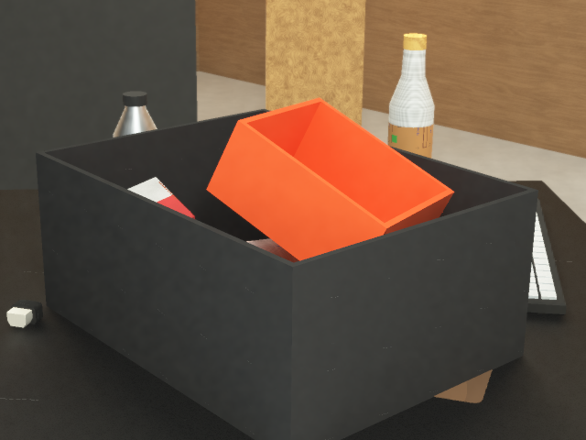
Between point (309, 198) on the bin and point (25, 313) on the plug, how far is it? Close to 0.354 metres.
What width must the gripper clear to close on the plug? That'd be about 0.036 metres.
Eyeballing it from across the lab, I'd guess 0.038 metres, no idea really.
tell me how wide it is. Roughly 0.036 metres.
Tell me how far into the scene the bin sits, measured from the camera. Maybe 0.926 metres.
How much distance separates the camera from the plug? Maybe 1.103 metres.
